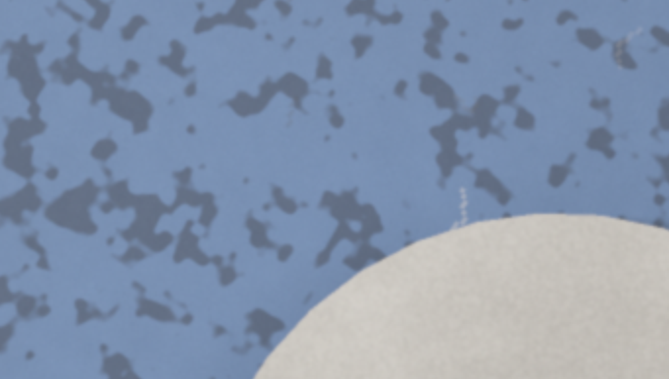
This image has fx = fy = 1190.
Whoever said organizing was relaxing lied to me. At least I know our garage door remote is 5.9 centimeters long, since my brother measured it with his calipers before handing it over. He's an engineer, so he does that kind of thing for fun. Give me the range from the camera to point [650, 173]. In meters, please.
0.148 m
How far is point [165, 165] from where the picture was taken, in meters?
0.153 m
